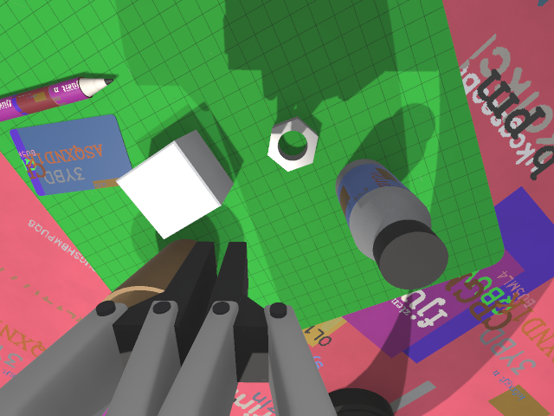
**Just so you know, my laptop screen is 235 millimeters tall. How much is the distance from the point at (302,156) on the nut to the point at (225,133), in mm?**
~60 millimeters

